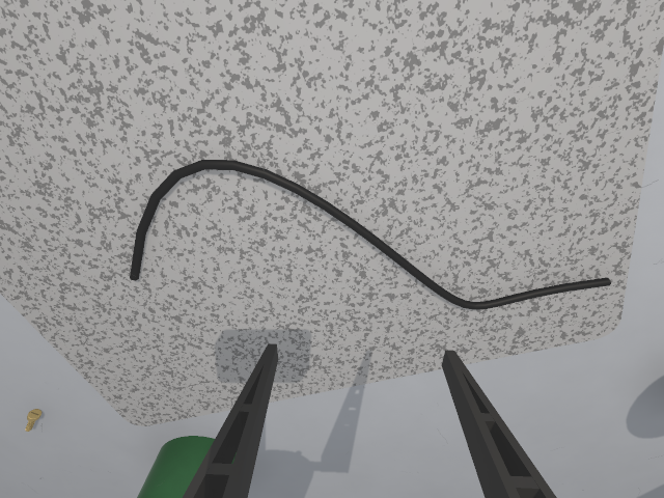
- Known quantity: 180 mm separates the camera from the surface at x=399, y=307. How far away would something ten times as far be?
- 1800 mm
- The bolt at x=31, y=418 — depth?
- 227 mm
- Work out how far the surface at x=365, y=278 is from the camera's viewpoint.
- 171 mm
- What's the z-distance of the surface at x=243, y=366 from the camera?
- 205 mm
